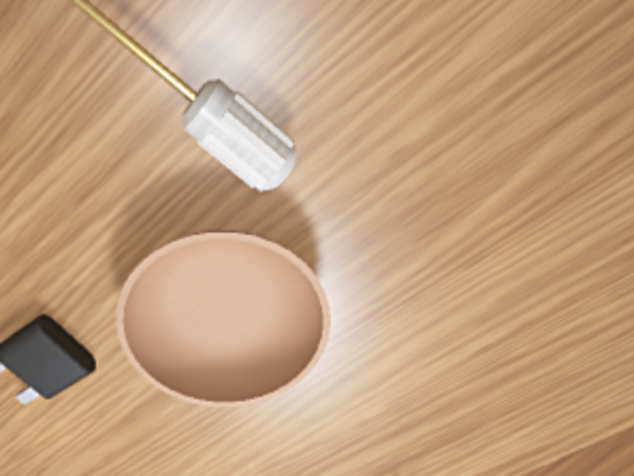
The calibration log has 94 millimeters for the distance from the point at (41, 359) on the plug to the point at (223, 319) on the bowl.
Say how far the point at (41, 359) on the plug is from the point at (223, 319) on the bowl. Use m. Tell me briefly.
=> From what you told me, 0.094 meters.
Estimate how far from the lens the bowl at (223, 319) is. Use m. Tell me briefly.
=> The depth is 0.249 meters.
